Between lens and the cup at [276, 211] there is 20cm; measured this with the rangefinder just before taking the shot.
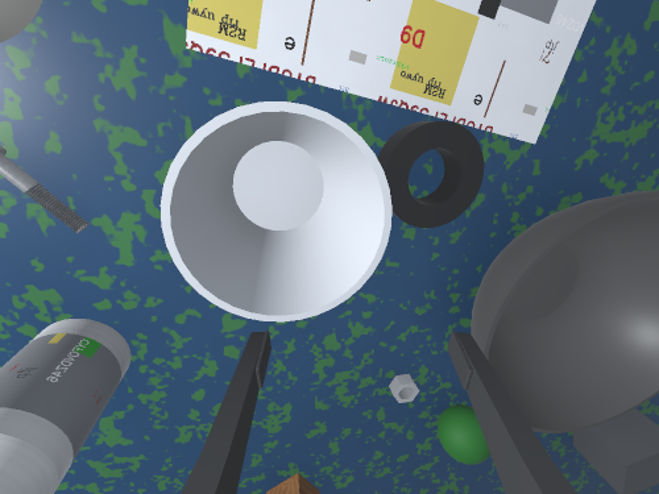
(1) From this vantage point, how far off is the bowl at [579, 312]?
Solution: 27.2cm.
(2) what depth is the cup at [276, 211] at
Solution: 20cm.
